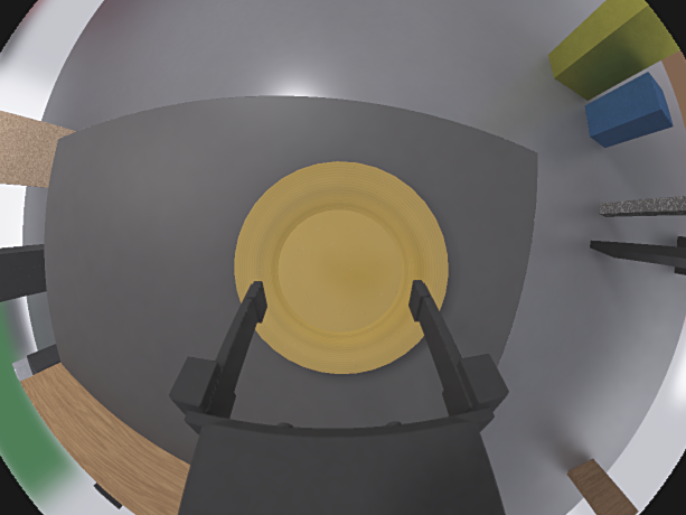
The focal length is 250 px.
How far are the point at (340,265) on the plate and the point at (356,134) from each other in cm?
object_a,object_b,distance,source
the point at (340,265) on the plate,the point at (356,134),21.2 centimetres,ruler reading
Using the given value, 21.2 centimetres.
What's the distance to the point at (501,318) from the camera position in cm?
The depth is 37.4 centimetres.
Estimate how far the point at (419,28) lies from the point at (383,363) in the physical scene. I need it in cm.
I get 194.2 centimetres.
